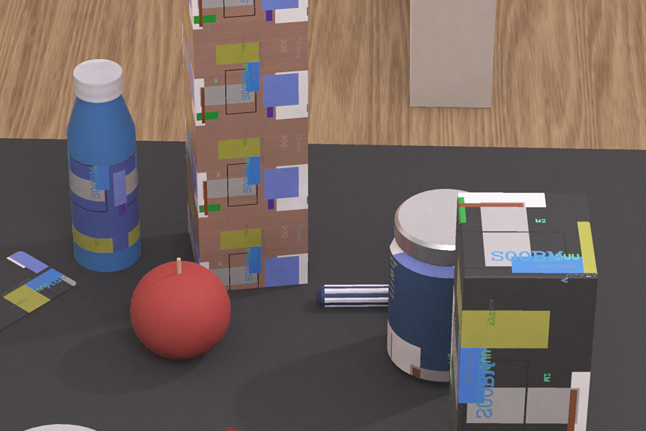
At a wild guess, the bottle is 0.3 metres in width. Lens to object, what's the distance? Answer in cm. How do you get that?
Actual size ~ 4.2 cm
Edge pixels: (68, 167), (136, 163)
Apparent size = sqrt((136 - 68)**2 + (167 - 163)**2) = 68 px
Focal length ~ 2580 px
Depth = focal length * actual size / apparent size = 2580 * 4.2 / 68 = 159.4 cm
